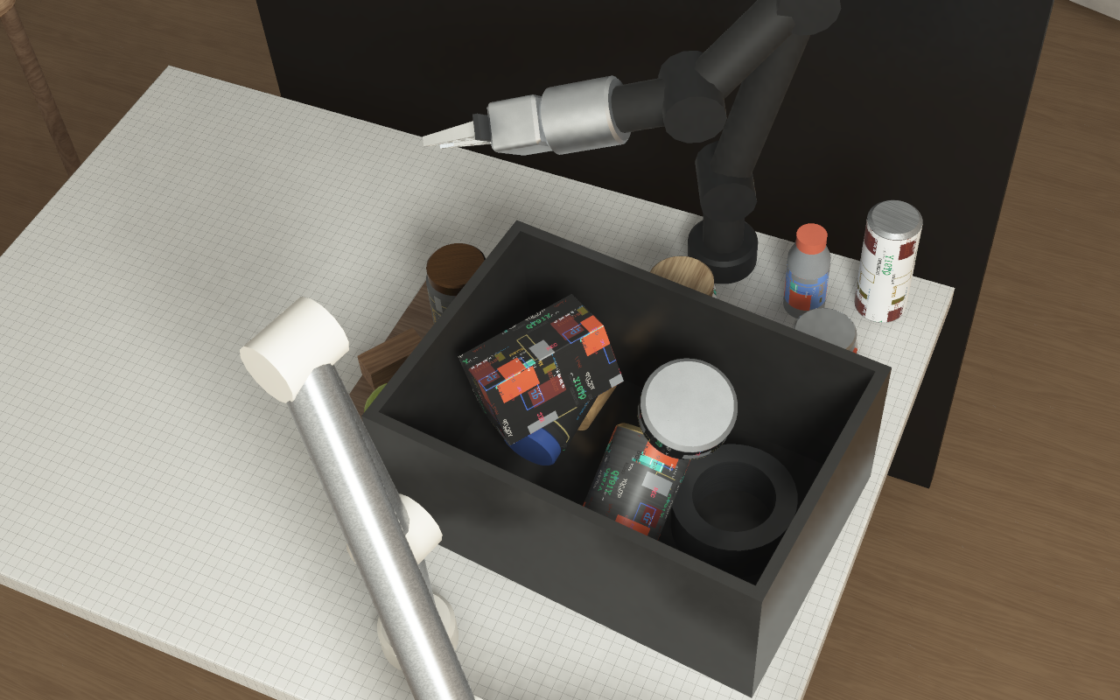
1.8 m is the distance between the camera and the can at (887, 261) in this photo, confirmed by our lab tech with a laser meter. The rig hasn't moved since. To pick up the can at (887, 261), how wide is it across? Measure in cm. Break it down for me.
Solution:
Depth = 180.0 cm, as given
Endpoints: (861, 256), (913, 266)
Size in pixels = sqrt((913 - 861)^2 + (266 - 256)^2) = 53 px
Focal length ≈ 1510 px
Real size = depth * size in pixels / focal length = 180.0 * 53 / 1510 = 6.3 cm
